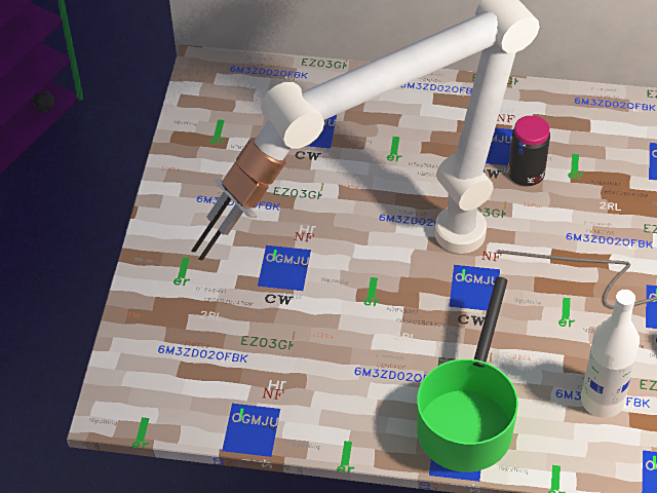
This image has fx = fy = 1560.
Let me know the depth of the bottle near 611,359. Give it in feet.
8.4
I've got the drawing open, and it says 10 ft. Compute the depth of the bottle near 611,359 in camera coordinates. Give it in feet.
10
